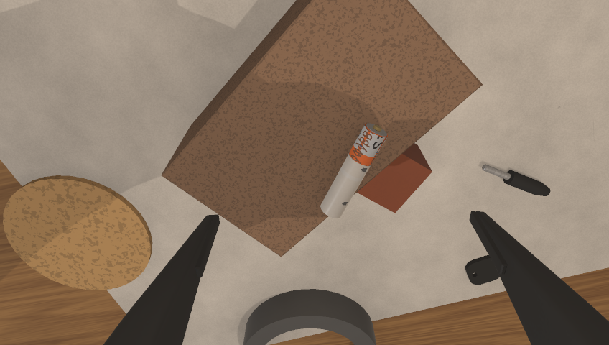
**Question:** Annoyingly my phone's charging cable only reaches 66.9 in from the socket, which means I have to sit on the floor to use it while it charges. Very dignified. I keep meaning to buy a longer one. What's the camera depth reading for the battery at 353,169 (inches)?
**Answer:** 6.6

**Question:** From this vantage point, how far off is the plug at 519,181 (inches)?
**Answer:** 9.4

